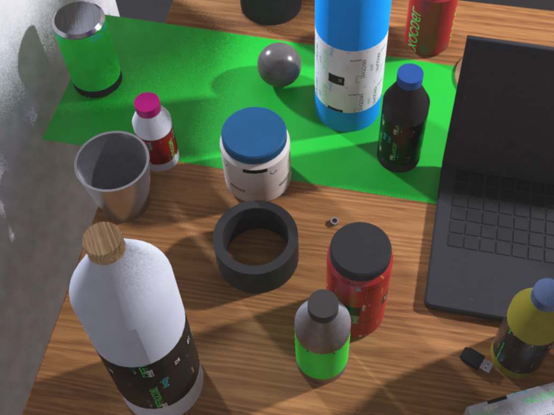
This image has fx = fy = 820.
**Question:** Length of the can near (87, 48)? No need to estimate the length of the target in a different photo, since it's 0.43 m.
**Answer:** Roughly 0.13 m

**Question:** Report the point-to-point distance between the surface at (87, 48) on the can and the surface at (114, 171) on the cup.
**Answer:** Roughly 0.159 m

